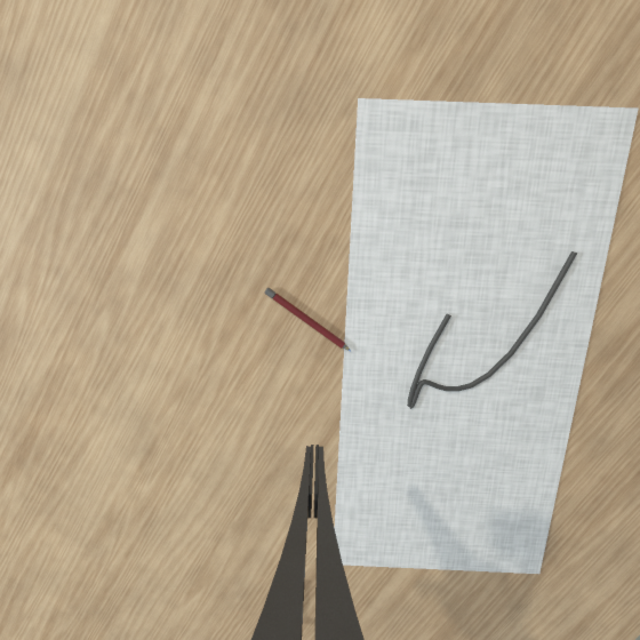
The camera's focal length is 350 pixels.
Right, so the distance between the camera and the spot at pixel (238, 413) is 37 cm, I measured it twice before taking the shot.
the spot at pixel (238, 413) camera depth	37 cm
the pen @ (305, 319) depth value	33.7 cm
